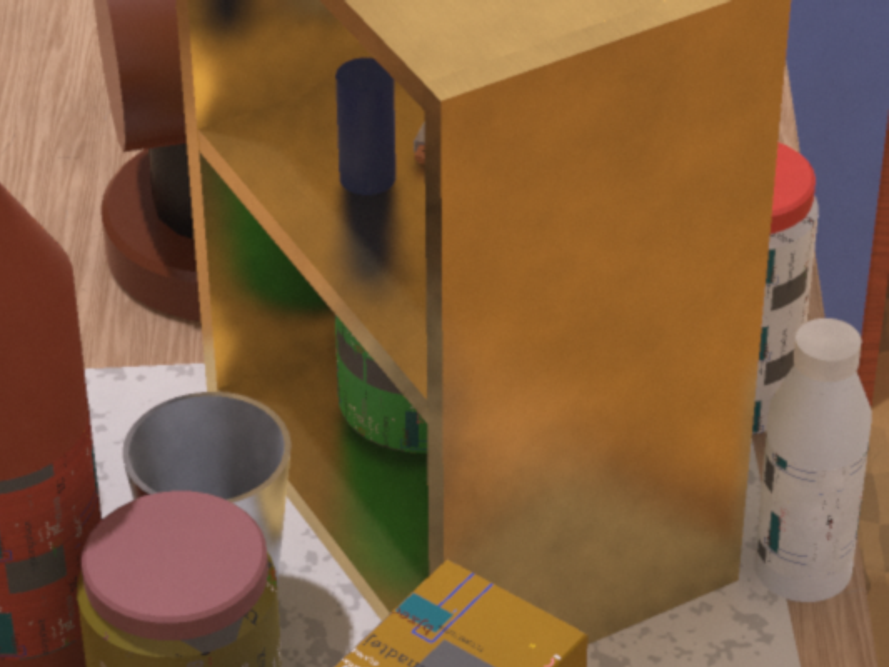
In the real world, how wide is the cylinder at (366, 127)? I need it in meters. 0.03 metres
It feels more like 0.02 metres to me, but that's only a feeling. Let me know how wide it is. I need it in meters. 0.03 metres
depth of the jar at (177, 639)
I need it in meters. 1.26 metres
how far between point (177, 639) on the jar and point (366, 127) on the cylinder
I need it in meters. 0.26 metres
